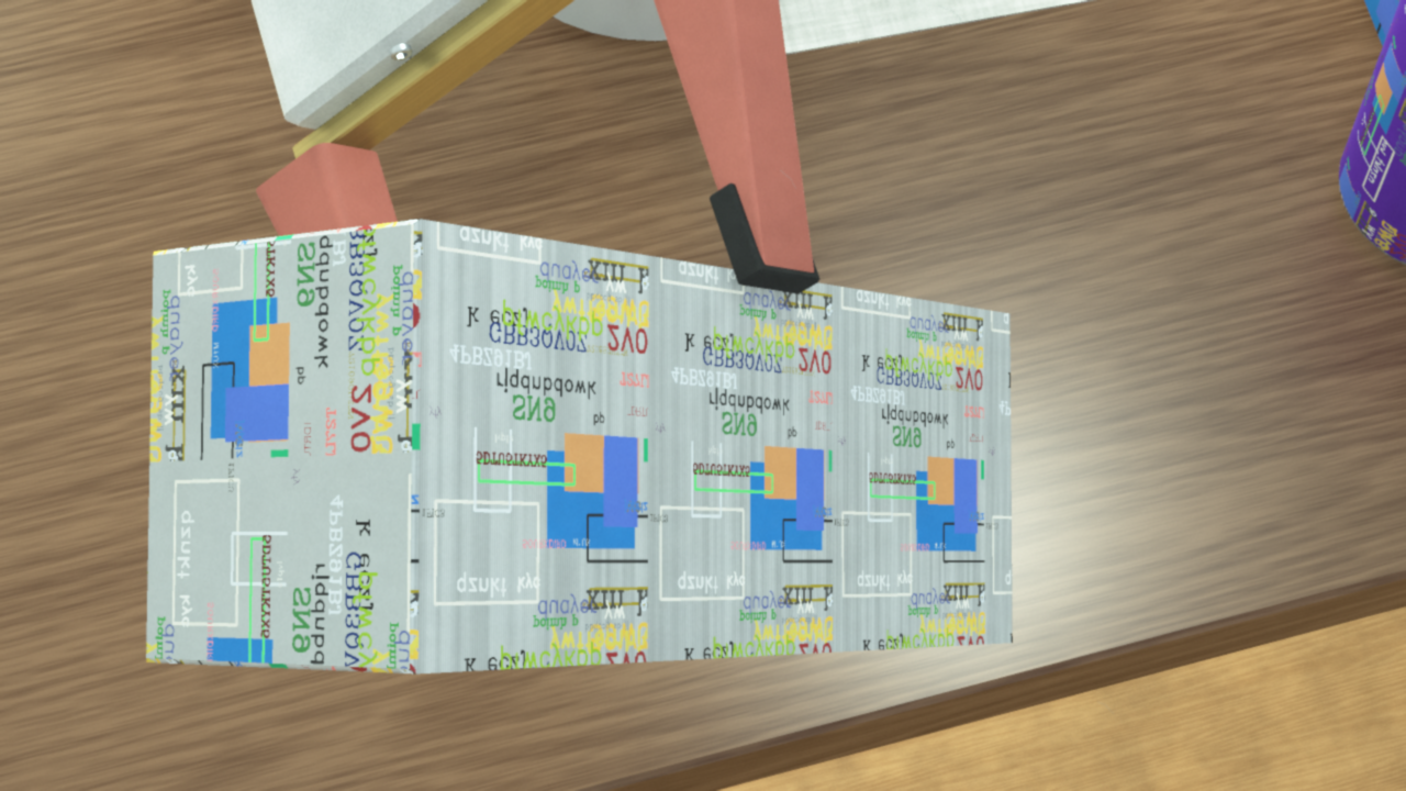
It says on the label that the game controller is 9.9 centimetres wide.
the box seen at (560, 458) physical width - 7.5 centimetres
